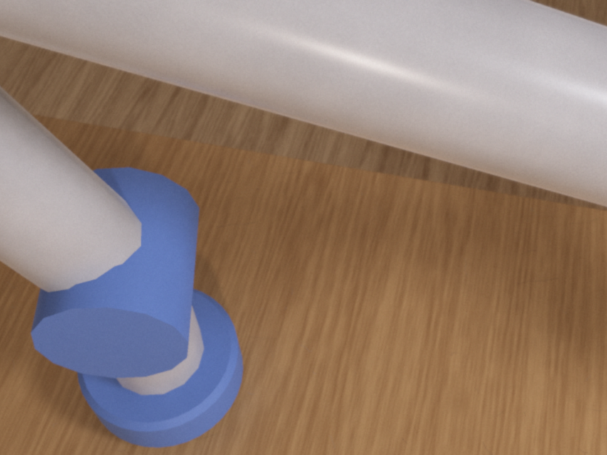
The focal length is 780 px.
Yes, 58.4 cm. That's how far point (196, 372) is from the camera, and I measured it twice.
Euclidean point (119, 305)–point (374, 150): 175.1 cm.
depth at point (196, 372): 58.4 cm.
